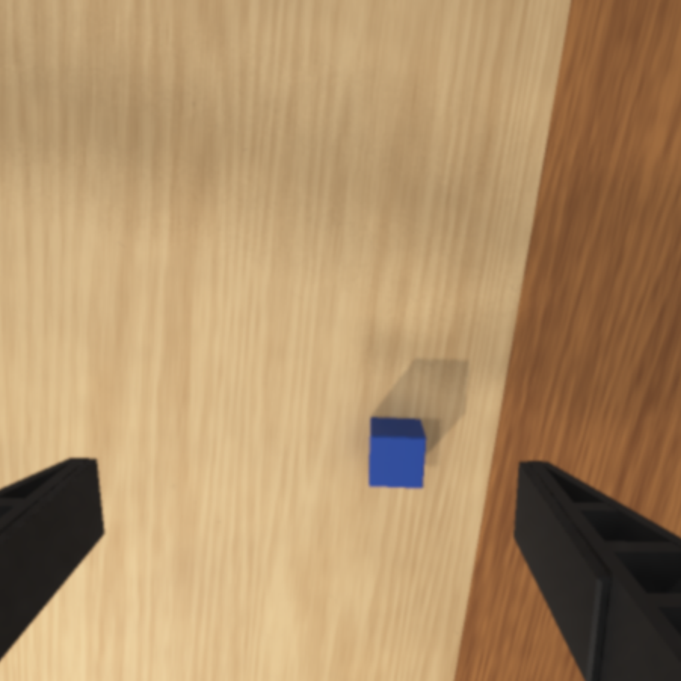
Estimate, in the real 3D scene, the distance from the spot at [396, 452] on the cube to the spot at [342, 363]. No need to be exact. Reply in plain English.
approx 5 cm
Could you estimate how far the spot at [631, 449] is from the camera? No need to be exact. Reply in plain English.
24 cm or so.
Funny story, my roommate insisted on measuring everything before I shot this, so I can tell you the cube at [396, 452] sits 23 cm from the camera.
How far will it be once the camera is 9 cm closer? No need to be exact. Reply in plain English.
It works out to 14 cm.
